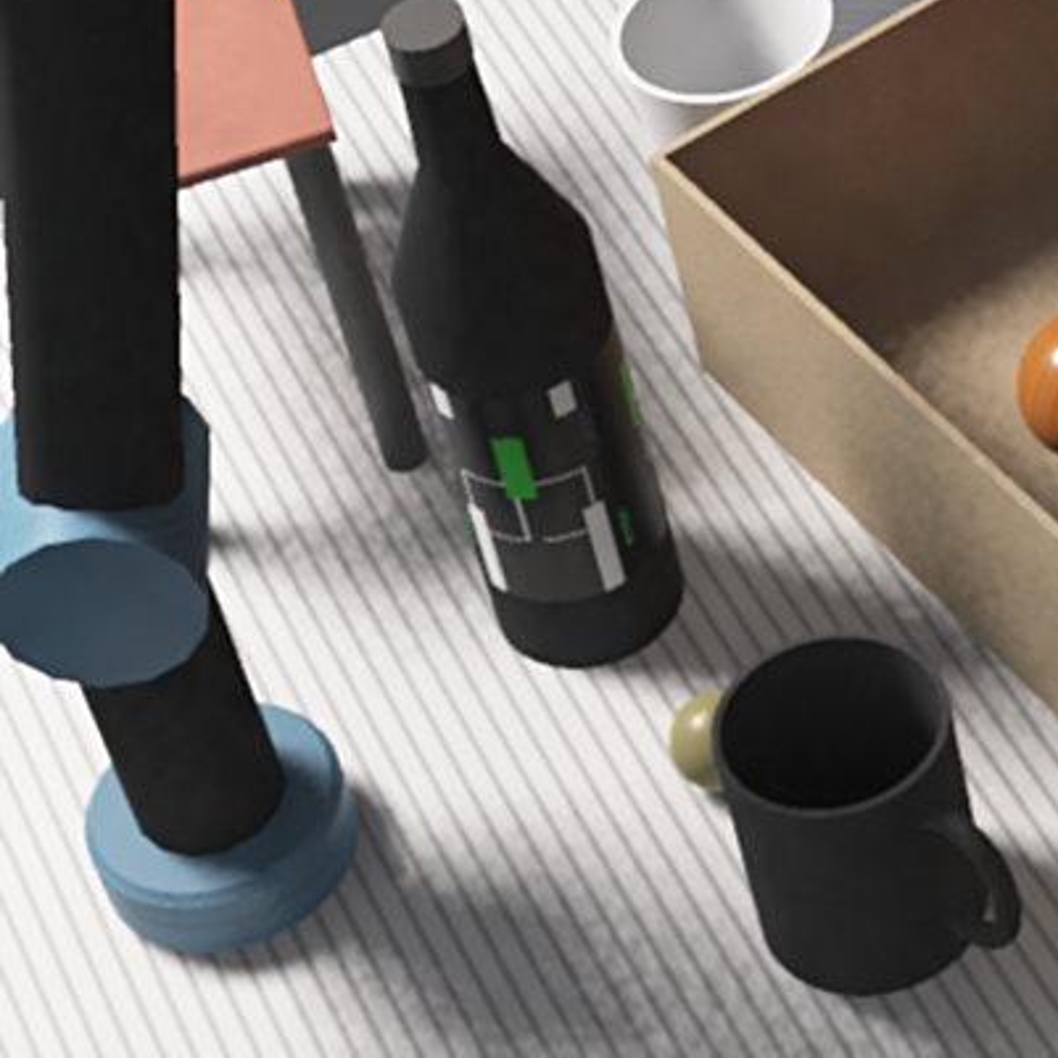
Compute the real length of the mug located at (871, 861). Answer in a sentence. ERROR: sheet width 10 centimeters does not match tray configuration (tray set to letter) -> Along its longest axis, the mug located at (871, 861) measures 13 centimeters.
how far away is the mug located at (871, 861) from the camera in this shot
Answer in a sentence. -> Along the camera's viewing axis, the mug located at (871, 861) is 155 centimeters out.
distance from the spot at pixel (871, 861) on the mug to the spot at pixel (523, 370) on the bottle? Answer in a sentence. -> In the real scene, the spot at pixel (871, 861) on the mug and the spot at pixel (523, 370) on the bottle are separated by 22 centimeters, point to point.
